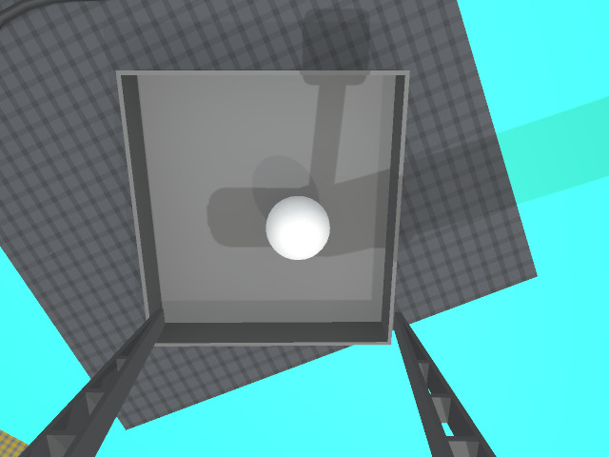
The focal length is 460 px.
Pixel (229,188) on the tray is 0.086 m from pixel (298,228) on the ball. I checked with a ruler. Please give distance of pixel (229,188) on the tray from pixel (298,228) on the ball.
The answer is 0.086 m.
